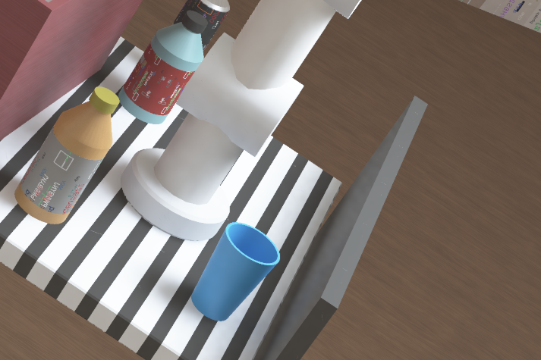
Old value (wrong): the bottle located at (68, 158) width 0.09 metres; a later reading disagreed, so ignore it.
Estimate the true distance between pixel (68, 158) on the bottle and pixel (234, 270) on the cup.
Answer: 0.21 metres
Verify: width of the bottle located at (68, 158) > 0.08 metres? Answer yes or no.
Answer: no
